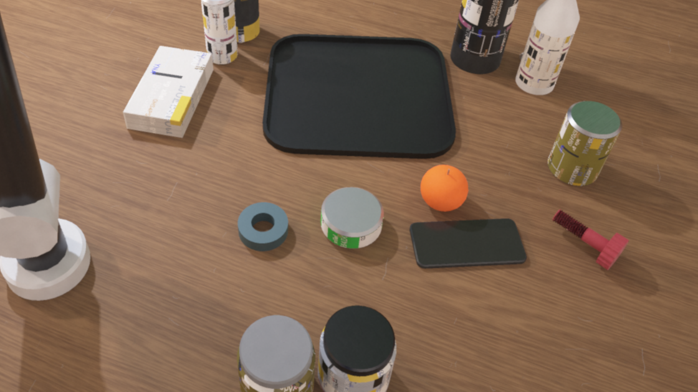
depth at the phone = 93.2 cm
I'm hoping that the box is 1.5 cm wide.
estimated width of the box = 10.1 cm
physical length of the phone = 14.9 cm
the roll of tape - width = 6.7 cm
